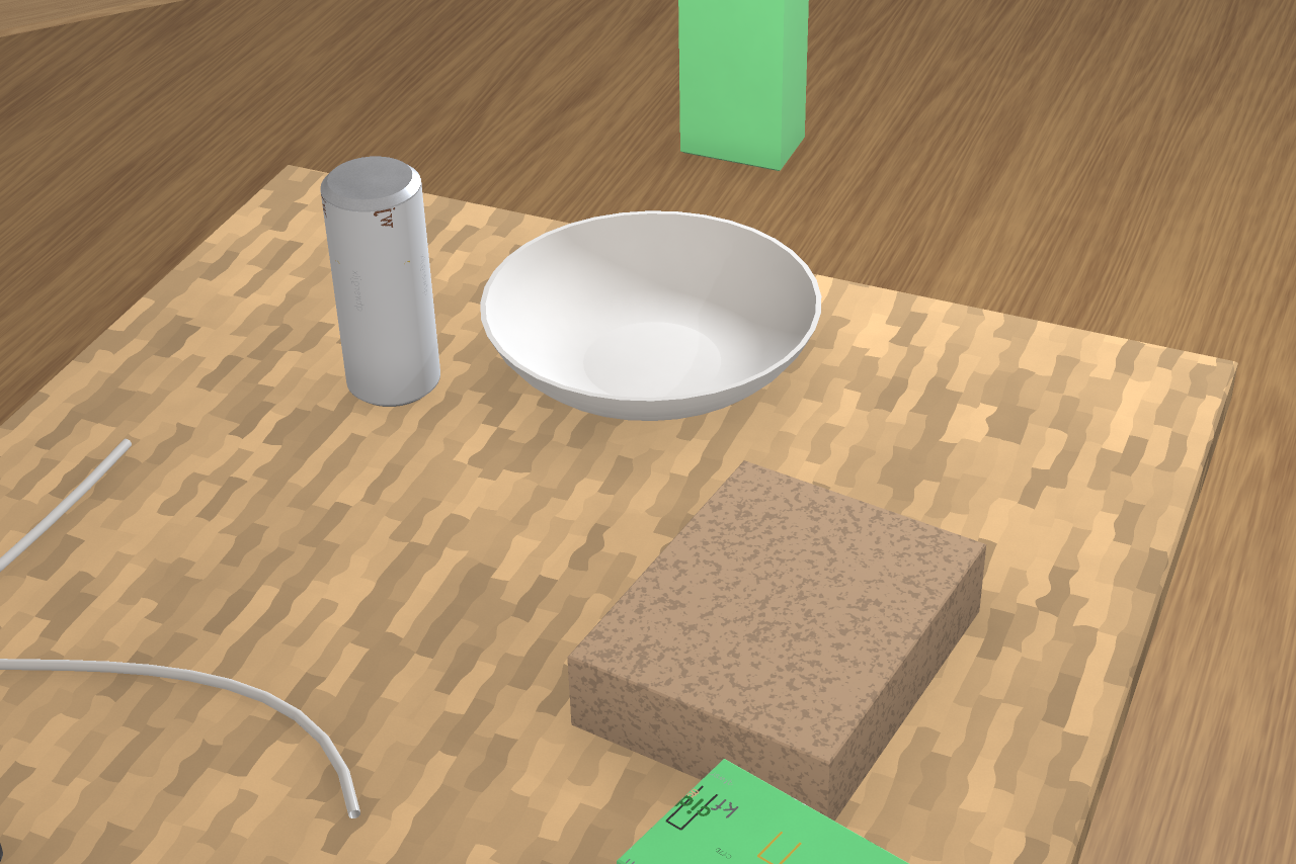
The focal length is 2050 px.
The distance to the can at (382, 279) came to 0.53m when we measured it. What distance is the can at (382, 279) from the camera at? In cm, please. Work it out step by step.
Depth = 53.0 cm (your figure)
Answer: 53.0 cm
